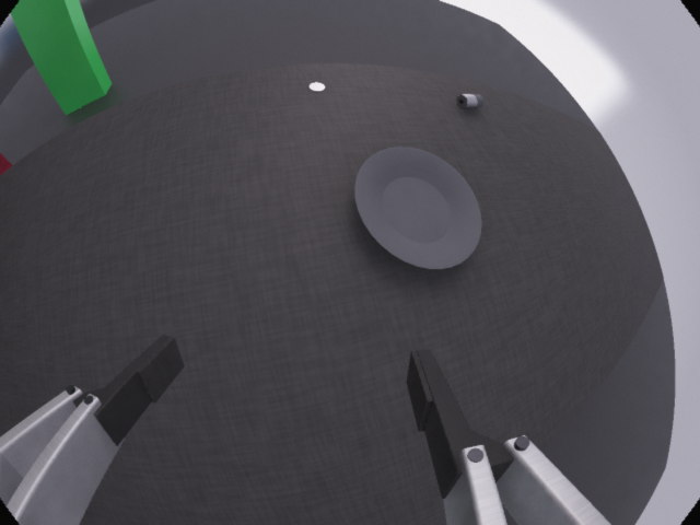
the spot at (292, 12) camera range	1.559 m
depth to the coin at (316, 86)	0.314 m
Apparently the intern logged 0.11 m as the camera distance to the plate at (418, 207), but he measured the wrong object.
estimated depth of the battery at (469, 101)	0.348 m
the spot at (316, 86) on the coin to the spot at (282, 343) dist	0.335 m
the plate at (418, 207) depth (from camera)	0.274 m
